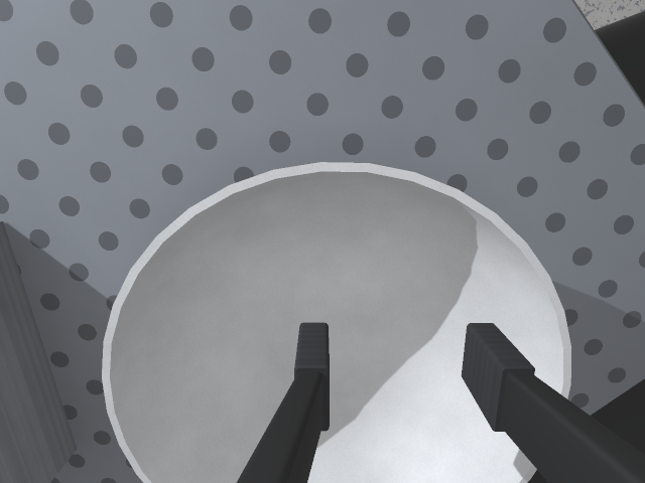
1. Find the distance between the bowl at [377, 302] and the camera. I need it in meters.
Approx. 0.189 meters.
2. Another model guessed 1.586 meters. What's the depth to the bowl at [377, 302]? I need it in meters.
Approx. 0.189 meters.
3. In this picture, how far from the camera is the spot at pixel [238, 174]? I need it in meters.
Approx. 0.177 meters.
